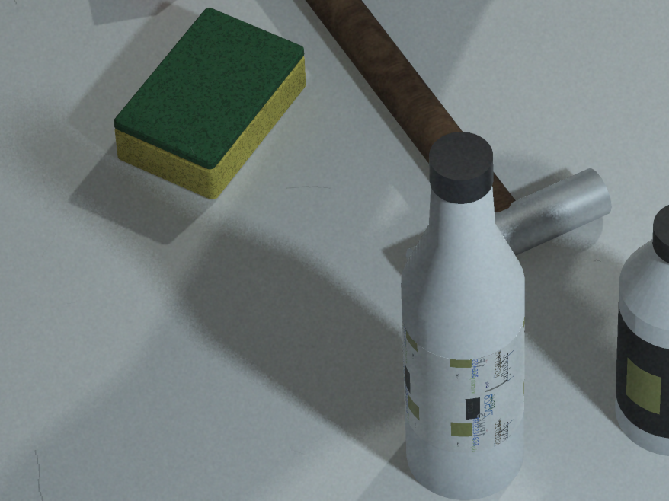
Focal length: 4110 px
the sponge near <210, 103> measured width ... 7 cm.
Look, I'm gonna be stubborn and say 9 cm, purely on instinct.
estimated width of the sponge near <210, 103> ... 7 cm.
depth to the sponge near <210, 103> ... 221 cm.
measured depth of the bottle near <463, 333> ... 197 cm.
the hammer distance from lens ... 221 cm.
